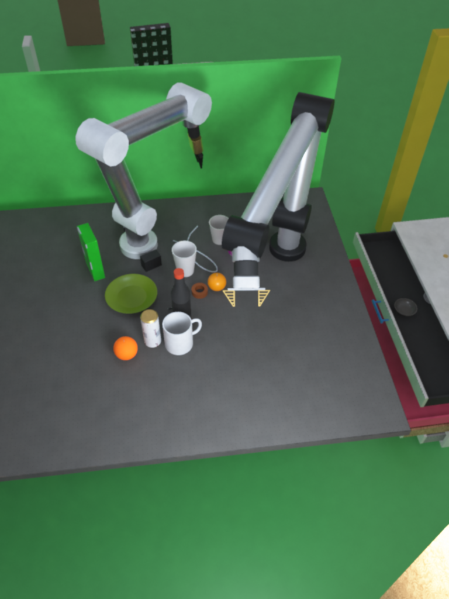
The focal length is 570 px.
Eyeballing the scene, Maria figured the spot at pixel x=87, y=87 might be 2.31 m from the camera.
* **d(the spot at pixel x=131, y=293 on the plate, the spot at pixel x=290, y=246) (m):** 0.58
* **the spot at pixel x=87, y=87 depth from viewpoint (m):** 1.94
